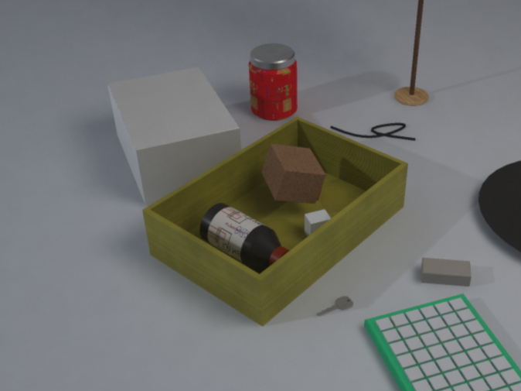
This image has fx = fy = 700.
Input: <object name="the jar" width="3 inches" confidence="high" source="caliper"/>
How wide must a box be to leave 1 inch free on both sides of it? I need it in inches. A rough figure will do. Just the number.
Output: 5
